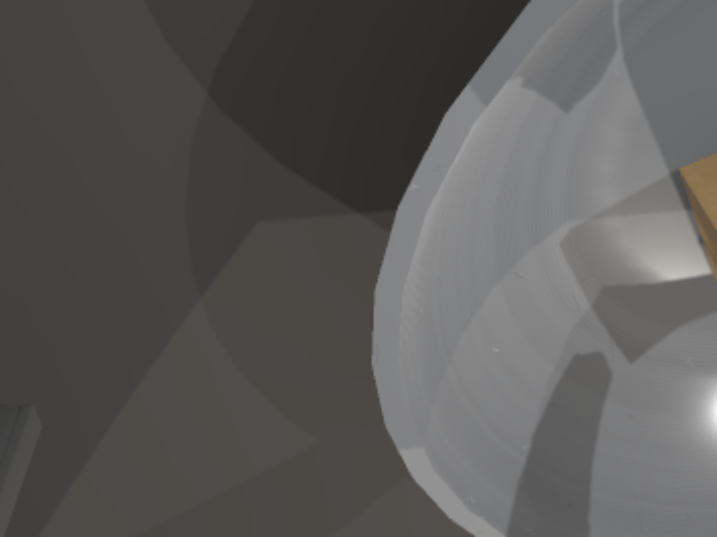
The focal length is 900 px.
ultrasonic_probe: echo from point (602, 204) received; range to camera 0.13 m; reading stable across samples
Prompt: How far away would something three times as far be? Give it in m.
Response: 0.39 m.

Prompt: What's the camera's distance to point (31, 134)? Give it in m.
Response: Roughly 0.119 m.

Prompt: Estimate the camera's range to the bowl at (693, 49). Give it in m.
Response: Roughly 0.113 m.

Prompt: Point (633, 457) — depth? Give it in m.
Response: Roughly 0.148 m.

